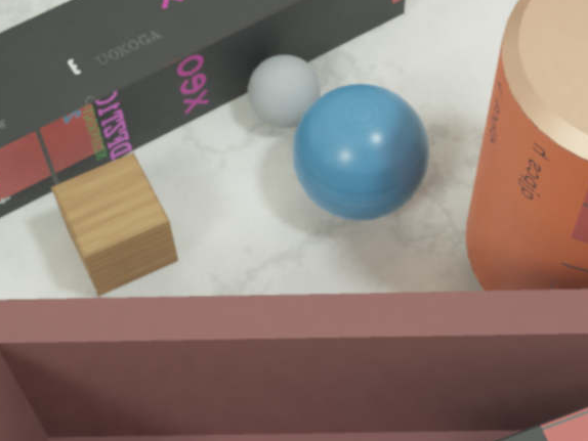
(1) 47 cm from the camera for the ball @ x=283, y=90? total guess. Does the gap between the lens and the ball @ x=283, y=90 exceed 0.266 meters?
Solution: yes
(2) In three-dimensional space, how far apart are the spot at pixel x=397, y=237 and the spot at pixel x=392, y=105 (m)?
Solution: 0.05
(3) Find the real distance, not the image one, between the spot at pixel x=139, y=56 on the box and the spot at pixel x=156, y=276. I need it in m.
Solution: 0.075
